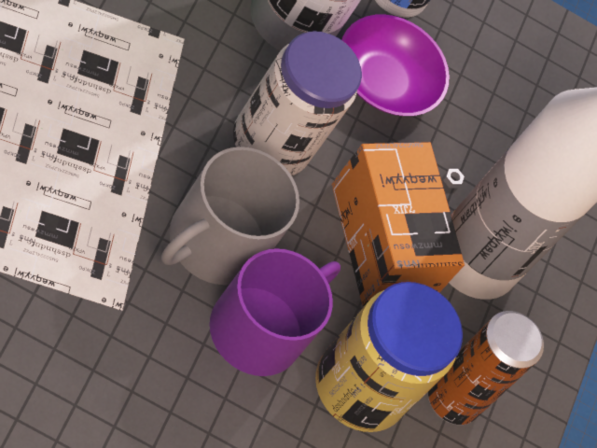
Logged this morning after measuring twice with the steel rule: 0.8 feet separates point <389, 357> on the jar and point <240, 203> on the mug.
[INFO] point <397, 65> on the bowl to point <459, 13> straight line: 0.4 feet
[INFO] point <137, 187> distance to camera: 6.2 feet
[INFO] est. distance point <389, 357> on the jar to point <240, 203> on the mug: 0.8 feet
